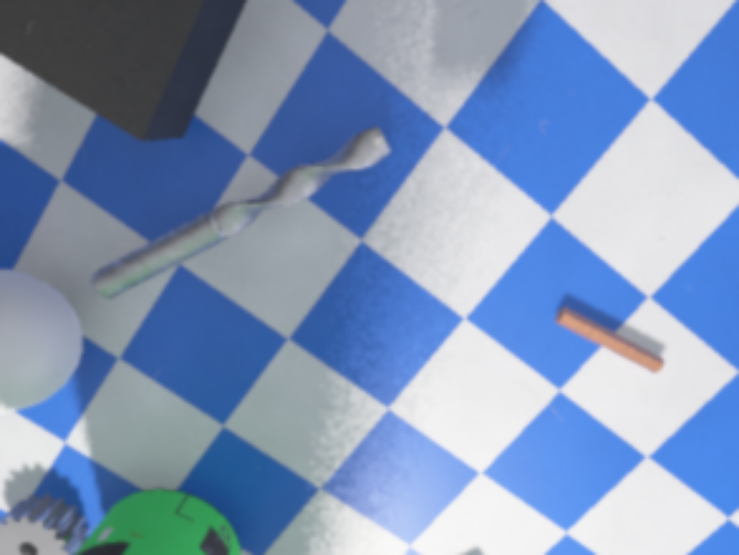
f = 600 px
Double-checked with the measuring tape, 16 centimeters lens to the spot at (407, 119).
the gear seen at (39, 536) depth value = 19 centimeters.
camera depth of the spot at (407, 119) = 16 centimeters.
